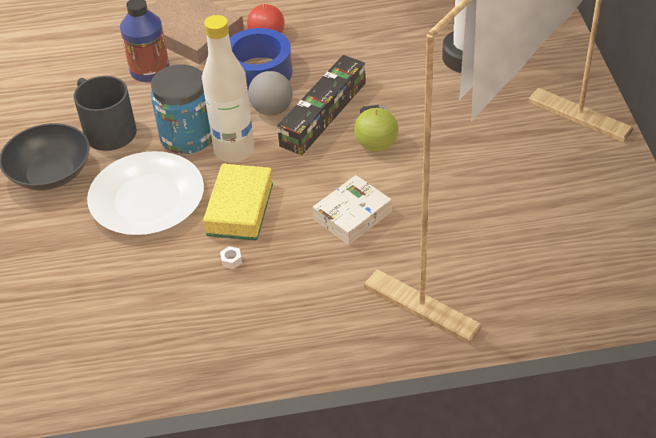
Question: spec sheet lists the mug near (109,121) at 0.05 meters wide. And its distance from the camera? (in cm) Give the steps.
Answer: True size ≈ 5.0 cm (from the question)
Opposite edges: (79, 118), (130, 106)
Size in pixels = √((130 - 79)² + (118 - 106)²) = 52 px
Focal length ≈ 1090 px
Distance = focal length · true size / size in pixels = 1090 · 5.0 / 52 = 104.8 cm
